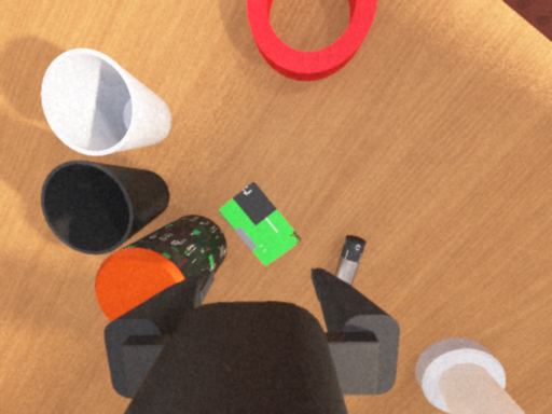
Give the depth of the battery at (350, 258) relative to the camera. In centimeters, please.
25.2
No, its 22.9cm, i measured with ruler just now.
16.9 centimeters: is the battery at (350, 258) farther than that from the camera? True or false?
True.
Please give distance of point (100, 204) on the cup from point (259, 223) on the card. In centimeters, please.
15
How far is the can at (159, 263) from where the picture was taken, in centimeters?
15.5
